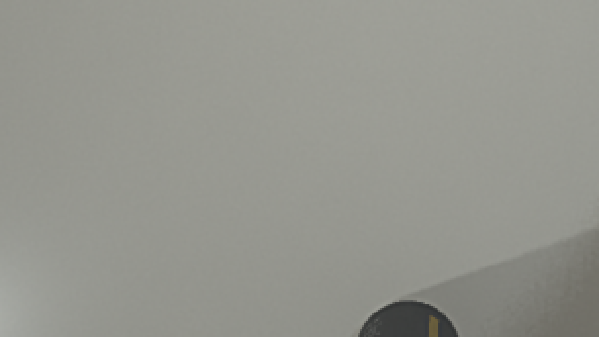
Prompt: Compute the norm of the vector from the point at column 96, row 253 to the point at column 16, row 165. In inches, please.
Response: 2.4in

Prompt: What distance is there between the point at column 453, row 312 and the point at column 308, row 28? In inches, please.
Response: 6.4in

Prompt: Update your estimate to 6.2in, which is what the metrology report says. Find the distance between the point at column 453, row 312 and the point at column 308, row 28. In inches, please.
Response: 6.2in

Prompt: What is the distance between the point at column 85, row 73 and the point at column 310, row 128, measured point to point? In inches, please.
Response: 4.5in

